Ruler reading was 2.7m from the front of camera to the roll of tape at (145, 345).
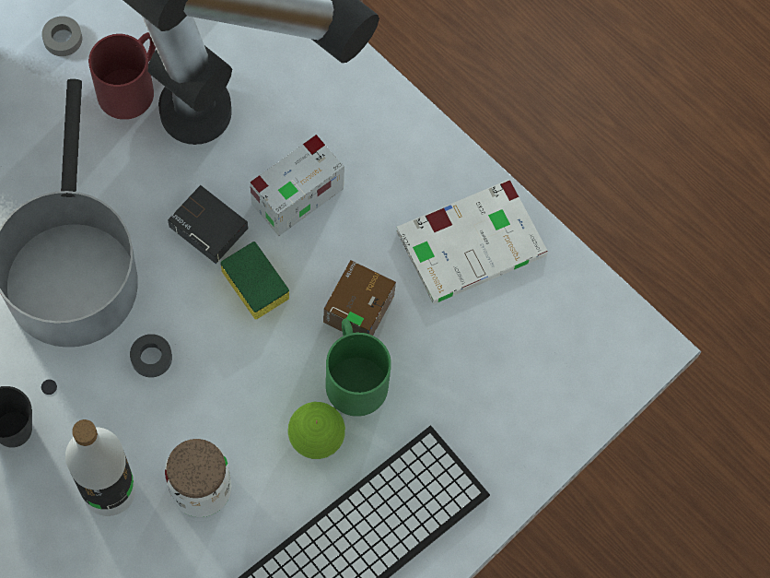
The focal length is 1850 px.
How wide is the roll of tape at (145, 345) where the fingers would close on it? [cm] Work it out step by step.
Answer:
Distance from the camera ≈ 270.0 cm (as stated)
Endpoints: (131, 360), (171, 350)
Size in the image = √((171 - 131)² + (360 - 350)²) = 41 px
Physical size = distance from the camera · size in the image / focal length = 270.0 · 41 / 1850 = 6.0 cm
